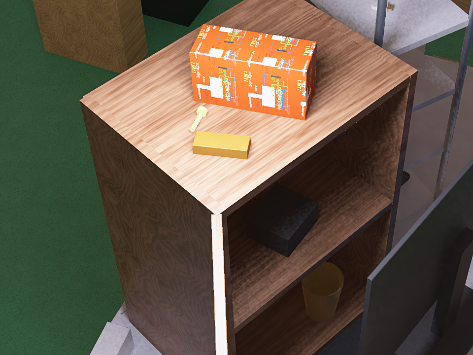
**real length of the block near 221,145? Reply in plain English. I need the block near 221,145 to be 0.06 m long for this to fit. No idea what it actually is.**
Along its longest axis, the block near 221,145 measures 0.08 m.

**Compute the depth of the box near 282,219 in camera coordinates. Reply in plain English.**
The depth at the box near 282,219 is 1.52 m.

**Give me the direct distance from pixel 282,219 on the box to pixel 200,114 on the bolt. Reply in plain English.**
The 3D distance between pixel 282,219 on the box and pixel 200,114 on the bolt comes to 0.28 m.

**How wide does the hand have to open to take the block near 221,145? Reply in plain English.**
In reality, the block near 221,145 is 0.03 m wide.

